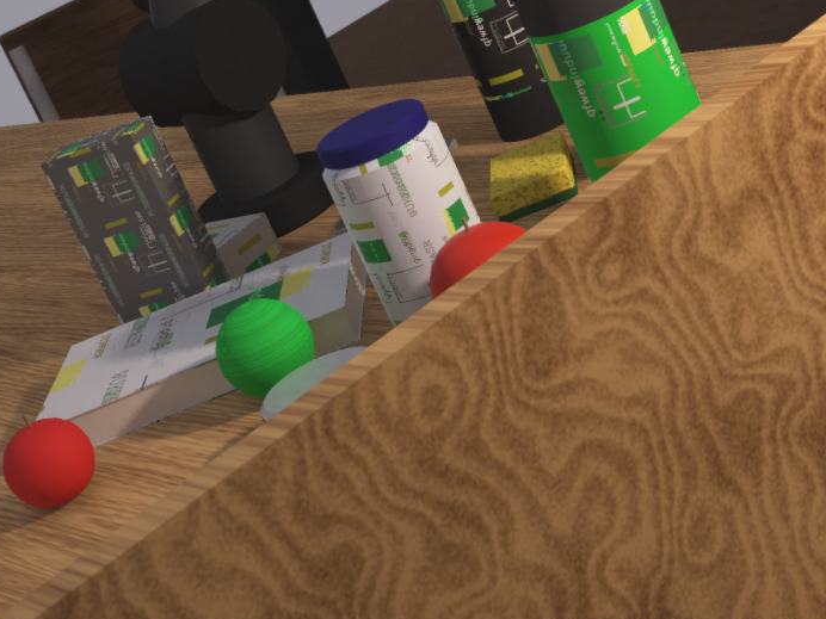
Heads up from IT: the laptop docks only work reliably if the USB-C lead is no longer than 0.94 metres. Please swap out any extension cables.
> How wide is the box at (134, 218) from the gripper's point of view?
0.1 metres.
